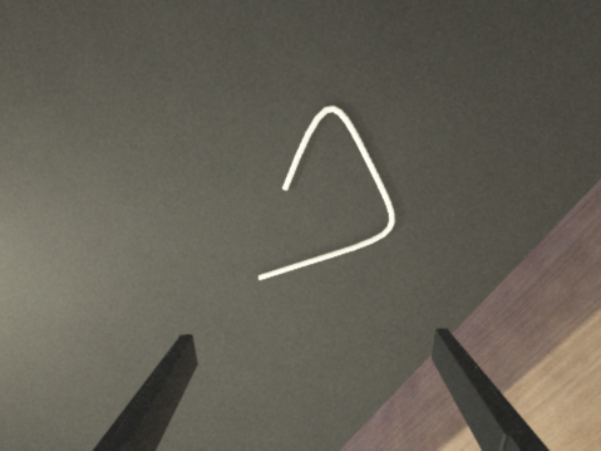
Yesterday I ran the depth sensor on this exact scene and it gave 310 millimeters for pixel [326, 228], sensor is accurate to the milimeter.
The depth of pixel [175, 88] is 278 millimeters.
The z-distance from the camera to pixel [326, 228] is 310 millimeters.
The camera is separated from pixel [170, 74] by 275 millimeters.
